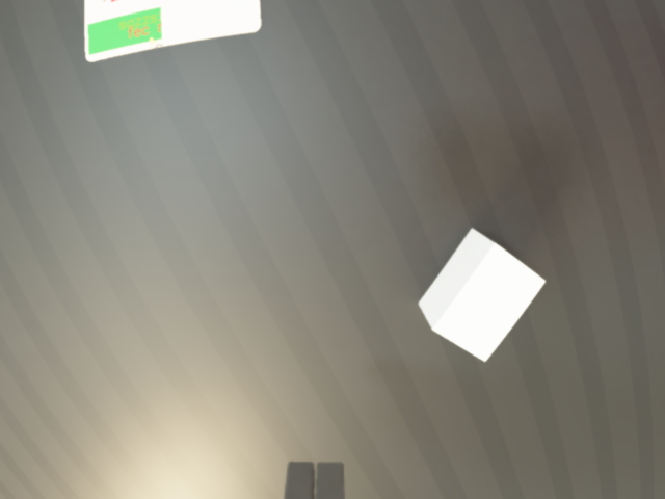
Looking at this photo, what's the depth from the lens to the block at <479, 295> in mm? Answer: 181 mm
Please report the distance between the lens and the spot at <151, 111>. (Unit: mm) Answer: 189 mm
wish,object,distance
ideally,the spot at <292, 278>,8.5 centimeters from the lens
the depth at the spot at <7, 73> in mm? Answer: 181 mm
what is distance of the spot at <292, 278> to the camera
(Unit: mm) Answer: 210 mm
